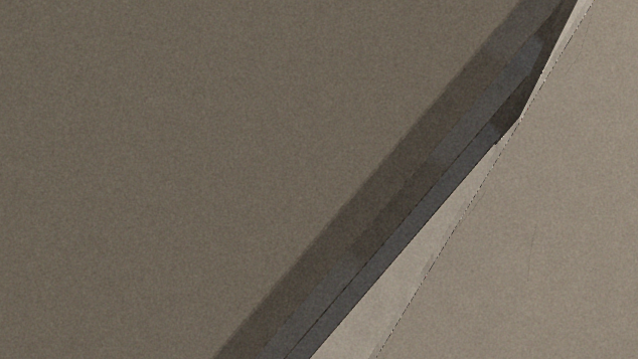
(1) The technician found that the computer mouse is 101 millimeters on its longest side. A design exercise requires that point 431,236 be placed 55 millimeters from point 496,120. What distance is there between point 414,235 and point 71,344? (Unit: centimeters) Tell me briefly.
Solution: Roughly 50 cm.
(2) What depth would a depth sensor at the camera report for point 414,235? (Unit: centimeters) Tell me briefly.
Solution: Looks like 154.9 cm.
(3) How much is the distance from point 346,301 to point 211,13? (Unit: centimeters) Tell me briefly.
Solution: About 48.6 cm.
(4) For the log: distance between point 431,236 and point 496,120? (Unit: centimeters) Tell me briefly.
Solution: Roughly 6.4 cm in a straight line.
